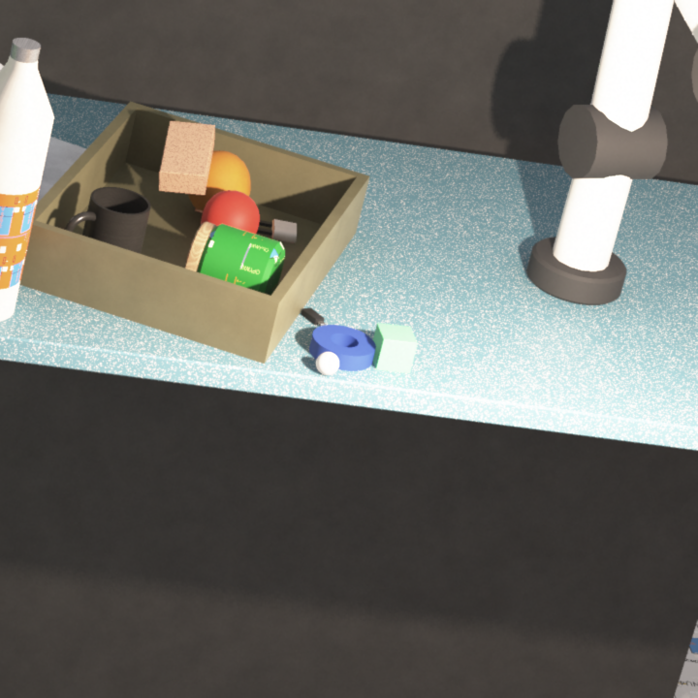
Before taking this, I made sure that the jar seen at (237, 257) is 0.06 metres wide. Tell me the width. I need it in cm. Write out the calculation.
Real size ≈ 6.0 cm (given)
There's nothing to calculate: the width is 6.0 cm.
